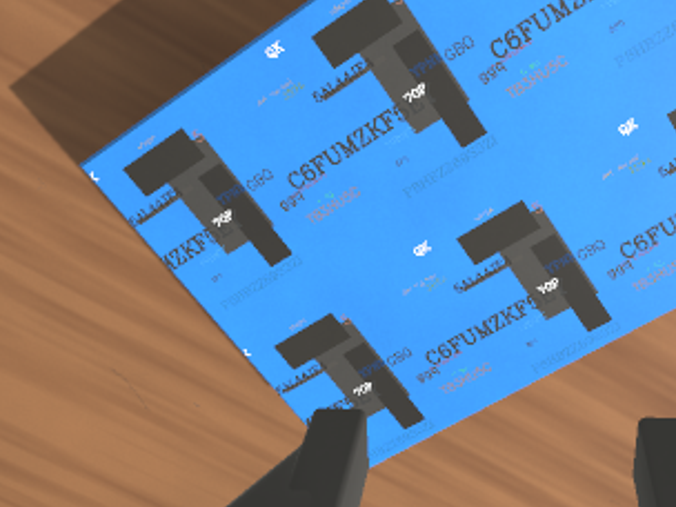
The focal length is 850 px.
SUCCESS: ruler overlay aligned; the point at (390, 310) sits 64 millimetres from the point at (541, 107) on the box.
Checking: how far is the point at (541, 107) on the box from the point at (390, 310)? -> 64 millimetres.
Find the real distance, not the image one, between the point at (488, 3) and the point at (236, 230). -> 82 millimetres.
